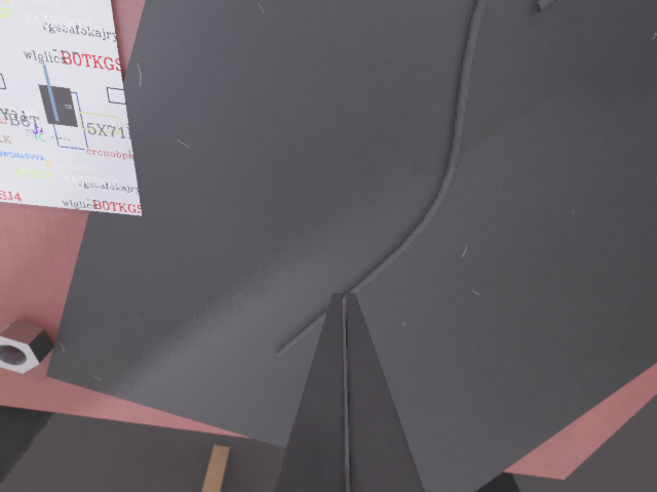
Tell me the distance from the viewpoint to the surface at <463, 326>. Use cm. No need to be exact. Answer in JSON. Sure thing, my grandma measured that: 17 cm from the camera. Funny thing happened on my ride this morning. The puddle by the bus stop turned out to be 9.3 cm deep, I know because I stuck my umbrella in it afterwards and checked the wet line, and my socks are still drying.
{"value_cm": 17}
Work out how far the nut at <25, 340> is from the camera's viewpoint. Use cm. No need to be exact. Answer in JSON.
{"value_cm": 15}
